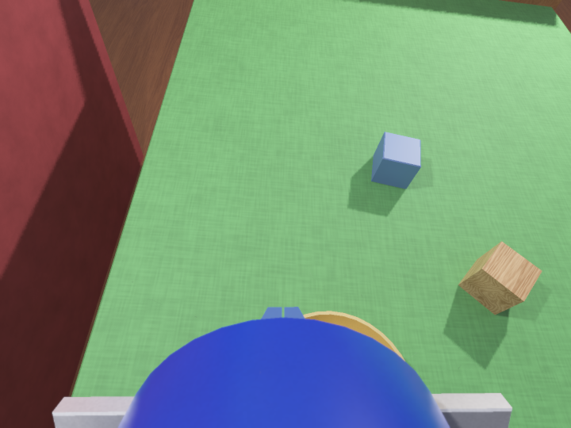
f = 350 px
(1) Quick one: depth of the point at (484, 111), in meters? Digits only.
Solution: 0.578
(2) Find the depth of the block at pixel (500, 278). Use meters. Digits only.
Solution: 0.361
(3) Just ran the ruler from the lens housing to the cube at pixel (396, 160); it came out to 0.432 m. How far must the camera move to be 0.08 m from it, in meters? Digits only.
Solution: 0.352
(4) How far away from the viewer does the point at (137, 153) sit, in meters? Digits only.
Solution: 1.235
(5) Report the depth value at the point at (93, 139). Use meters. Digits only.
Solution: 0.905
